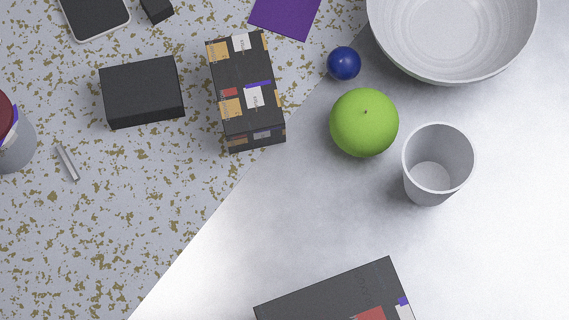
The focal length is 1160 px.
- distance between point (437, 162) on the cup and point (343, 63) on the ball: 0.15 m
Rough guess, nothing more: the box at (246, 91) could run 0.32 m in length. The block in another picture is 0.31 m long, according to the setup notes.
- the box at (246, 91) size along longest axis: 0.13 m
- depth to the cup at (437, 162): 1.32 m
